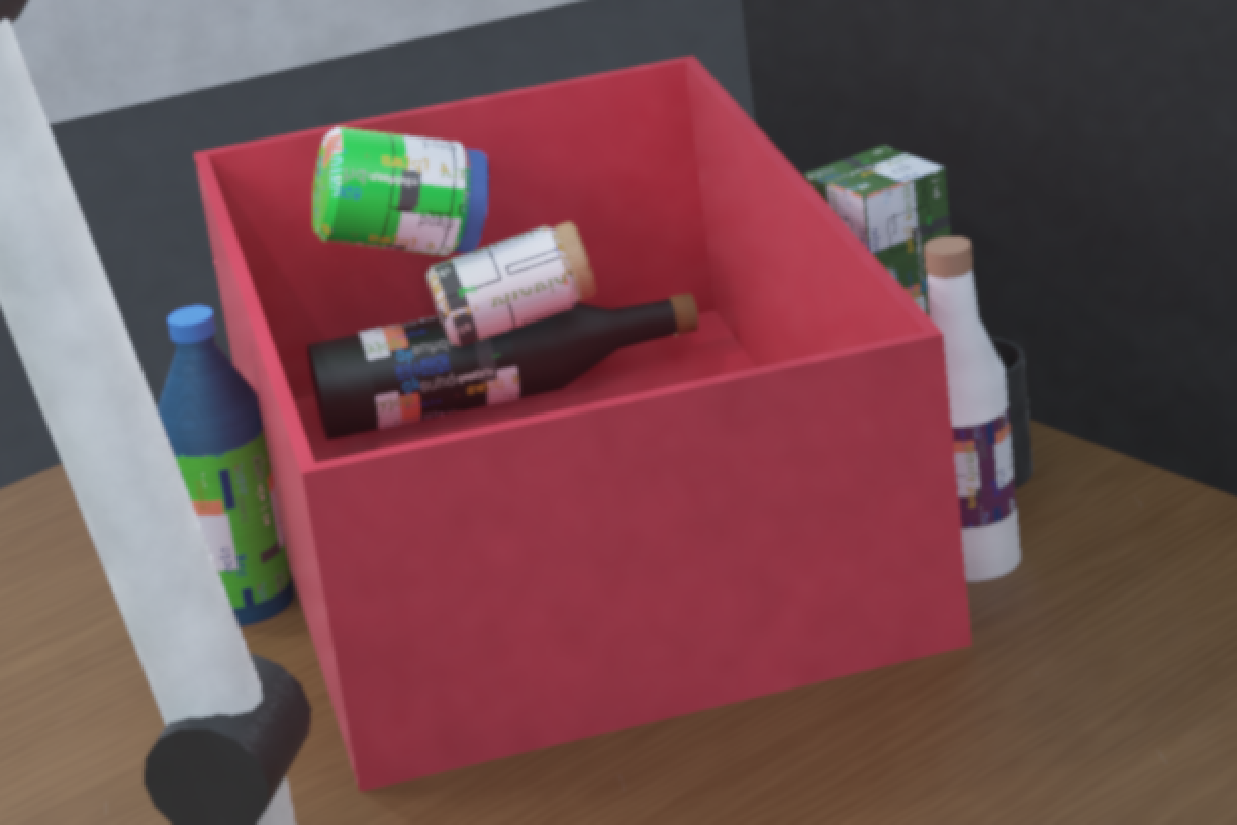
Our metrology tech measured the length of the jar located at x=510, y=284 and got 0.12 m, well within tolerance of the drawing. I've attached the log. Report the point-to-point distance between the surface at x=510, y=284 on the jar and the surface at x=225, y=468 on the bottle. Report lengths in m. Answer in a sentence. The segment joining the surface at x=510, y=284 on the jar and the surface at x=225, y=468 on the bottle has a length of 0.32 m.
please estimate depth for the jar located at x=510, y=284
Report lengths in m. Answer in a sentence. Seen from the camera, the jar located at x=510, y=284 lies at a depth of 2.25 m.
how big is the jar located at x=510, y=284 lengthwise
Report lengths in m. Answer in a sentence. The span of the jar located at x=510, y=284 along its longest direction is 0.12 m.
